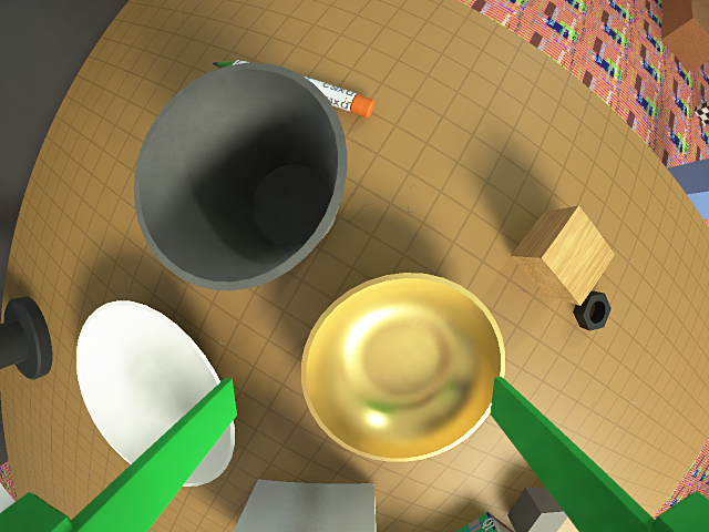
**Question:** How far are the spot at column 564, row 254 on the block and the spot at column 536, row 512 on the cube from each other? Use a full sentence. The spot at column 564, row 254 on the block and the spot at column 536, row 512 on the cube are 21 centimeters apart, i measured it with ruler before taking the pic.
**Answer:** The vector from the spot at column 564, row 254 on the block to the spot at column 536, row 512 on the cube has a length of 21 centimeters.

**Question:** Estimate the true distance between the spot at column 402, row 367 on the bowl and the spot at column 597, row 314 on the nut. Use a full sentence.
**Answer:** Taking depth into account, the spot at column 402, row 367 on the bowl and the spot at column 597, row 314 on the nut are 15.5 centimeters apart.

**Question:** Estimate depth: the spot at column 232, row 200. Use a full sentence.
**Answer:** The distance from the camera to the spot at column 232, row 200 is 17.2 centimeters.

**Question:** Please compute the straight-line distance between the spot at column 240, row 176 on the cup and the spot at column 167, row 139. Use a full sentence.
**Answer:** The direct distance between the spot at column 240, row 176 on the cup and the spot at column 167, row 139 works out to 6.6 centimeters.

